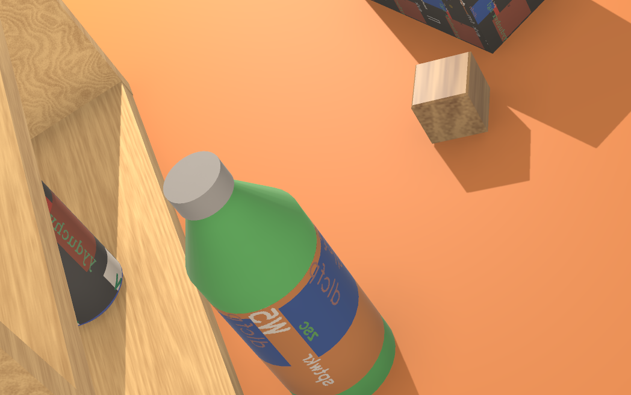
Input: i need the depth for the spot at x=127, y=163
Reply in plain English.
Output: 856 mm.
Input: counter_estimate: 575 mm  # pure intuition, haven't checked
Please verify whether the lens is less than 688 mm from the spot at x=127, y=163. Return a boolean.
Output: False
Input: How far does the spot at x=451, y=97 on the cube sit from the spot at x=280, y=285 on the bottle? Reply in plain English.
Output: I'd say 188 mm.
